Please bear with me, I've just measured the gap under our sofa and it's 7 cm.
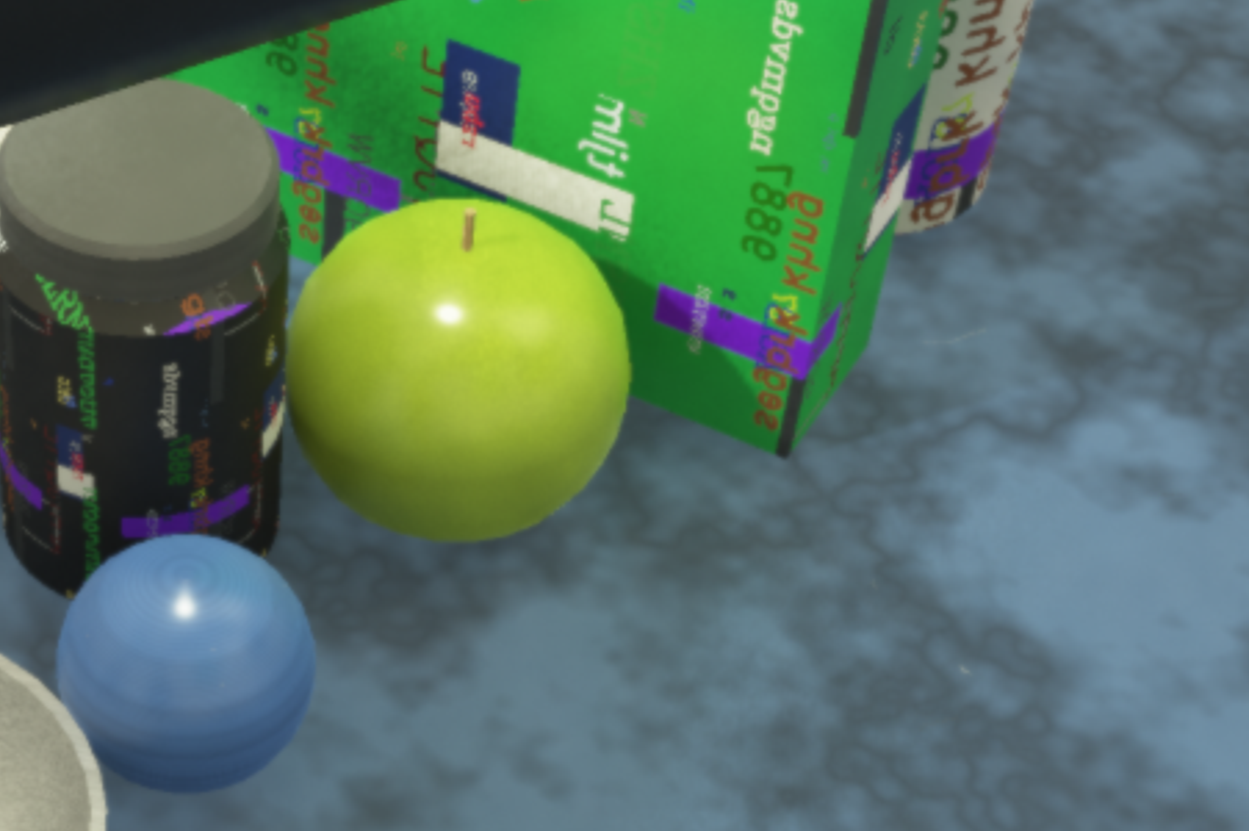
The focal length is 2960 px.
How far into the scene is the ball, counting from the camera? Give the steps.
Actual size: about 5.2 cm
Edges: (59, 663), (314, 663)
Apparent size = 314 - 59 = 255 px
Depth = focal length * actual size / apparent size = 2960 * 5.2 / 255 = 60.4 cm
